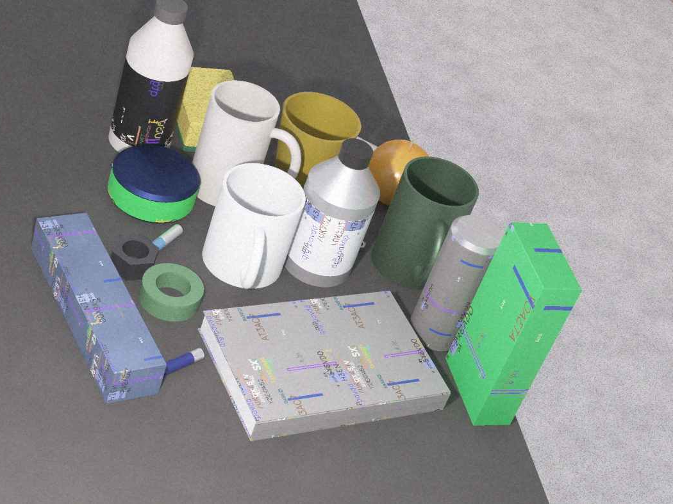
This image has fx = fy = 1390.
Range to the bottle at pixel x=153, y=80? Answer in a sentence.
The depth at the bottle at pixel x=153, y=80 is 133.4 centimetres.
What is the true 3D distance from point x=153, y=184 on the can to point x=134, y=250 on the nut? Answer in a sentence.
The segment joining point x=153, y=184 on the can and point x=134, y=250 on the nut has a length of 7.3 centimetres.
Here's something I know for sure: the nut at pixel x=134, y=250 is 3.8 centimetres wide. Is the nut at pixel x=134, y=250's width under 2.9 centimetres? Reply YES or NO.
NO
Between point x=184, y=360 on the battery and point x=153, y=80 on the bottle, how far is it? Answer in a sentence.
Taking depth into account, point x=153, y=80 on the bottle and point x=184, y=360 on the battery are 28.9 centimetres apart.
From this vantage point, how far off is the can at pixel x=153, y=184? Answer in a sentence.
Seen from the camera, the can at pixel x=153, y=184 lies at a depth of 128.5 centimetres.
